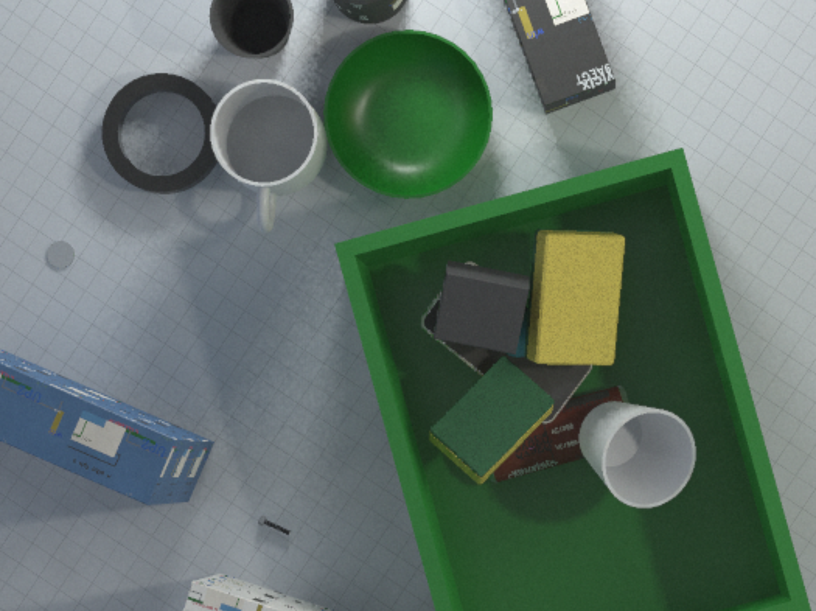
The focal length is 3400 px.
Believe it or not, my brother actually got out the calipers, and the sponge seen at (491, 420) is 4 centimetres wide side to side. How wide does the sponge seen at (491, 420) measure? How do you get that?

Real span ≈ 4.0 cm (your figure)
There's nothing to calculate: the width is 4.0 cm.
